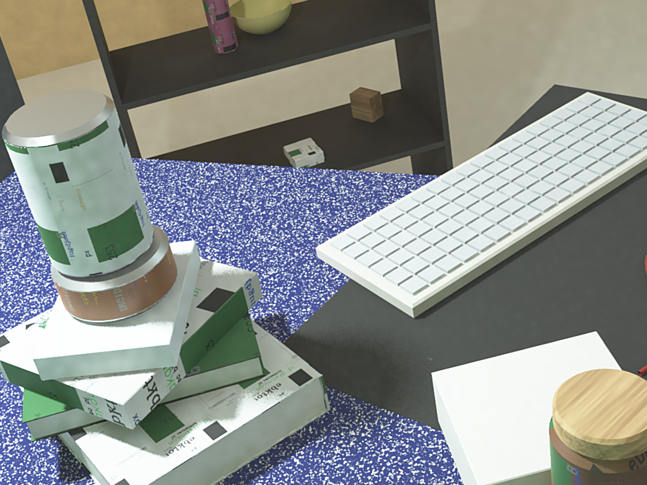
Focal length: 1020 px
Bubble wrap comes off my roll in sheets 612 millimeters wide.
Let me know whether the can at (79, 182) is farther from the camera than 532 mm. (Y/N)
Y
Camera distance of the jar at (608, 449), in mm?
approx. 517 mm
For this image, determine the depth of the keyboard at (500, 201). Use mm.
approx. 907 mm
